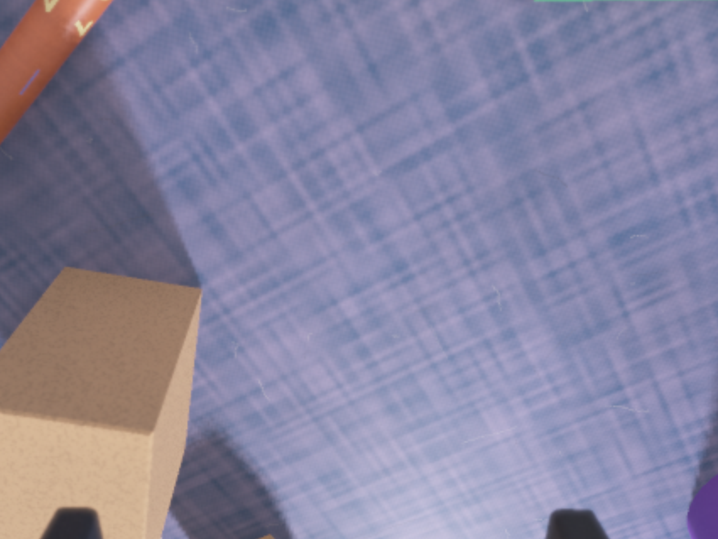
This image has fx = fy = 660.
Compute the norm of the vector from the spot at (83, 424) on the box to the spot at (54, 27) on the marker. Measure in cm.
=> 10.3 cm
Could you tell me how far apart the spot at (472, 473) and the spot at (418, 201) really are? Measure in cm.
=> 11.9 cm
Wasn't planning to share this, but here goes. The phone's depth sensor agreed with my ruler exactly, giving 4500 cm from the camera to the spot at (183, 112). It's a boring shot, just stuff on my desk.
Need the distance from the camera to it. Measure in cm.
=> It looks closer to 19.6 cm, so I'd double-check that 4500 cm.
